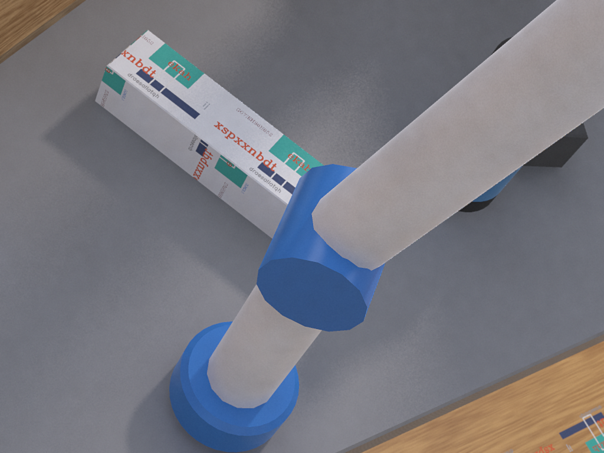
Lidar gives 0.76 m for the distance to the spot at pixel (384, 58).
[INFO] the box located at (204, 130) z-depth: 0.65 m
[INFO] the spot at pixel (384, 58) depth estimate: 0.76 m
